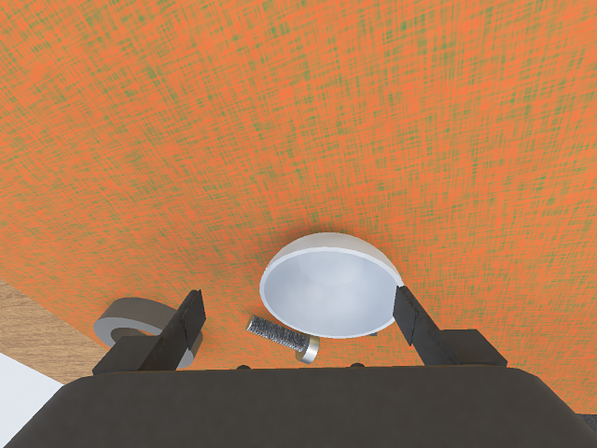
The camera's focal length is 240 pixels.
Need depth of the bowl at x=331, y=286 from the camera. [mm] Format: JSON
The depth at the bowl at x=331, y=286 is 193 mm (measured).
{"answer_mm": 193}
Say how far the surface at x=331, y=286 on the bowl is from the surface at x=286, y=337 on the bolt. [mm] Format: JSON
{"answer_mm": 76}
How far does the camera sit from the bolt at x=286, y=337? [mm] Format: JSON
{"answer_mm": 224}
